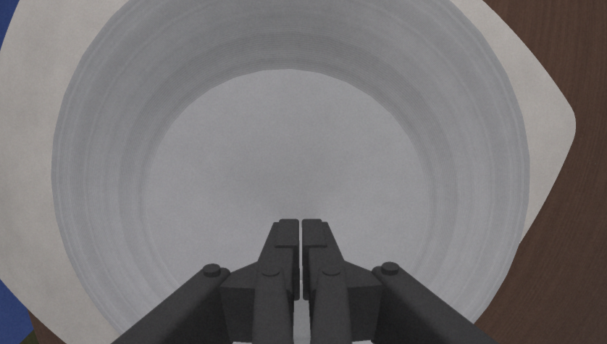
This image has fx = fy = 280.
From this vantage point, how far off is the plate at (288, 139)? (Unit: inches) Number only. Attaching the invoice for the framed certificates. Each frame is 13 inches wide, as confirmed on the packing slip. 4.7
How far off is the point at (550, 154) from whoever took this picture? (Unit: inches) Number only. 5
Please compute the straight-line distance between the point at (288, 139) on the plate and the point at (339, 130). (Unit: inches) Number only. 0.9
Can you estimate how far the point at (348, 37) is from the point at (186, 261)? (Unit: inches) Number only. 5.3
